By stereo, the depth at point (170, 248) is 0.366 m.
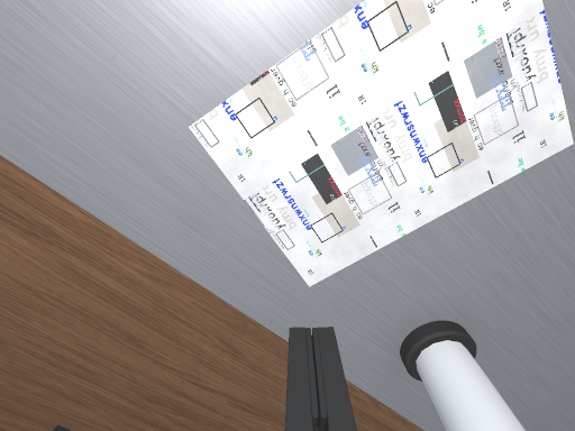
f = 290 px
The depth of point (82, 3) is 0.263 m.
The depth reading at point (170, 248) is 0.366 m.
